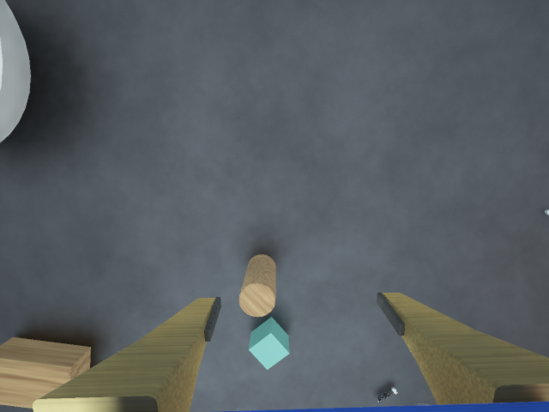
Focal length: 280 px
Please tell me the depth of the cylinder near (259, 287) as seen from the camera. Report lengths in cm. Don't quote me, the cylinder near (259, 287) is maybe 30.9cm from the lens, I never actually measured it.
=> 22.1cm
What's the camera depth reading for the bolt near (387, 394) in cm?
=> 30.8cm
